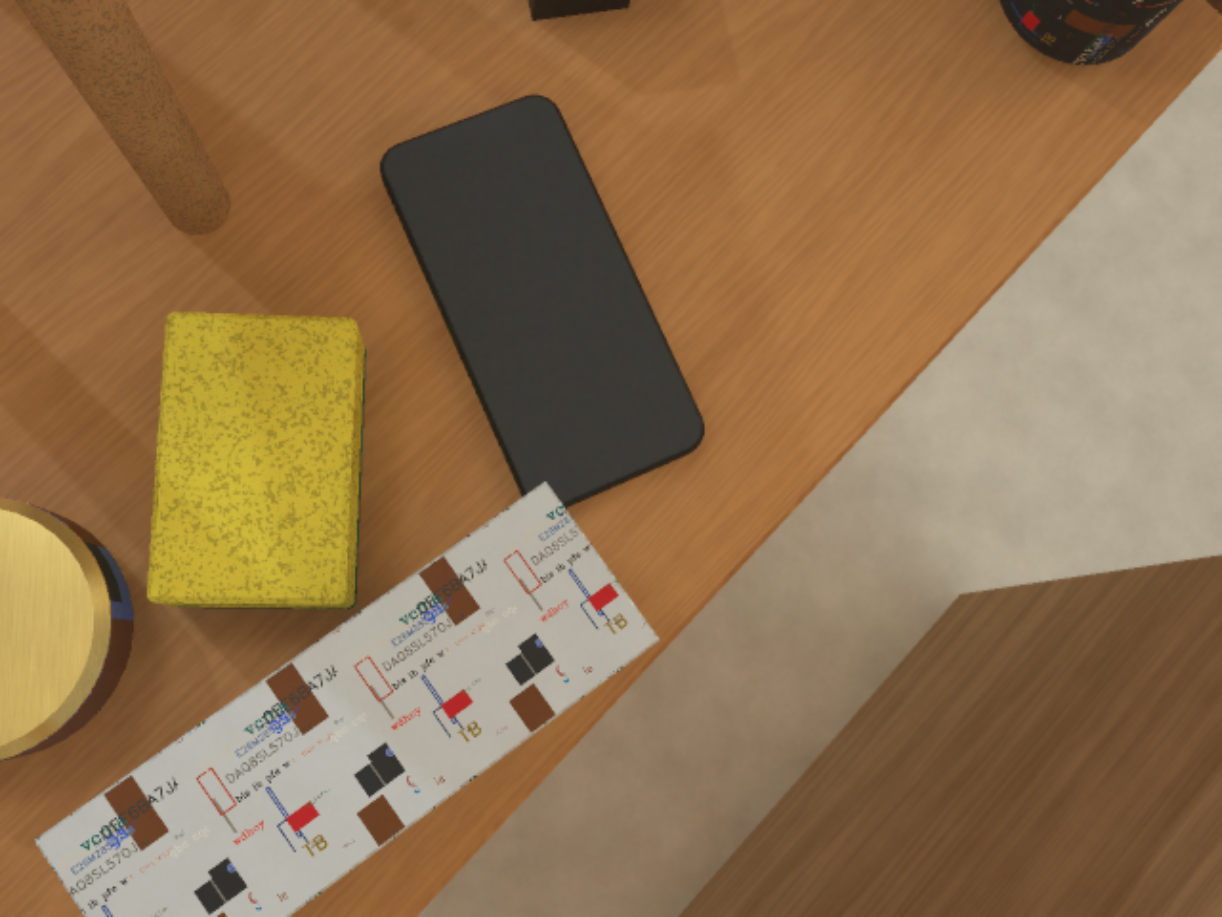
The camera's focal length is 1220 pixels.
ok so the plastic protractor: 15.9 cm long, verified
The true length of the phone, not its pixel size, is 14.9 cm.
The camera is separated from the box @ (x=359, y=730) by 34.2 cm.
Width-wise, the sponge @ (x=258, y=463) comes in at 6.5 cm.
